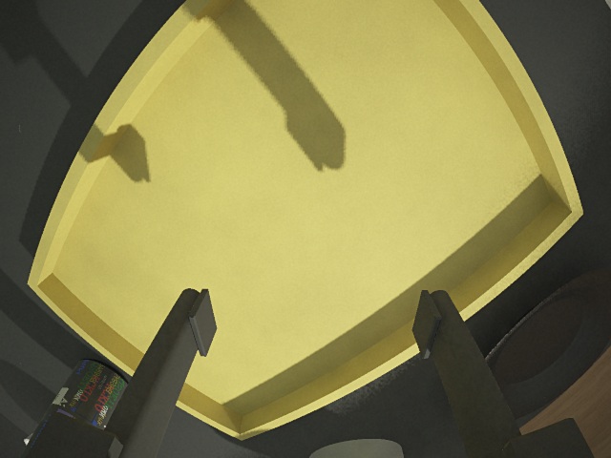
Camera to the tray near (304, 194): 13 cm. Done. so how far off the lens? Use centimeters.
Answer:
13 cm
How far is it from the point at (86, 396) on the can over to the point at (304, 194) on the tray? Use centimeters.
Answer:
21 cm
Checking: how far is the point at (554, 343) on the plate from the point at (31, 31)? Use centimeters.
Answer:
42 cm
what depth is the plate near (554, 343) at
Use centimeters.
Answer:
17 cm
